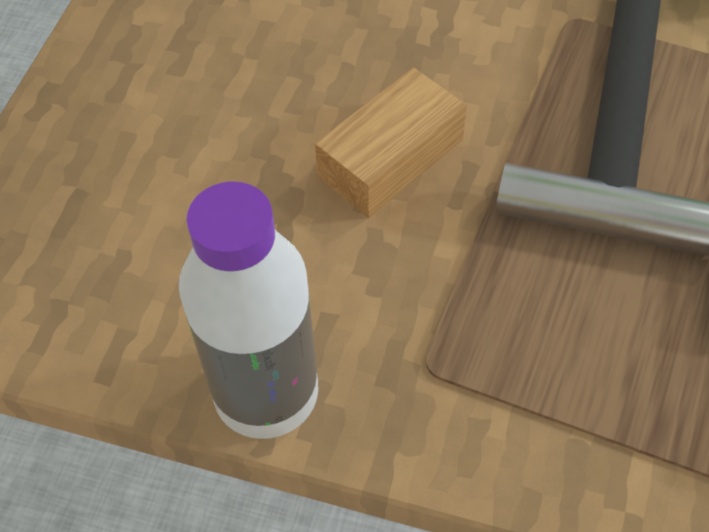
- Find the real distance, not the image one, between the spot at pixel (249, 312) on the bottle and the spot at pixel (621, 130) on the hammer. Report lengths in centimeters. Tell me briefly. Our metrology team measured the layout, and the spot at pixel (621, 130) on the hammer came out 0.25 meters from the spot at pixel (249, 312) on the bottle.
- No need to estimate: it's 25cm.
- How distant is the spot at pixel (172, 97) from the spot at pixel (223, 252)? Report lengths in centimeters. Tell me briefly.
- 25.4cm
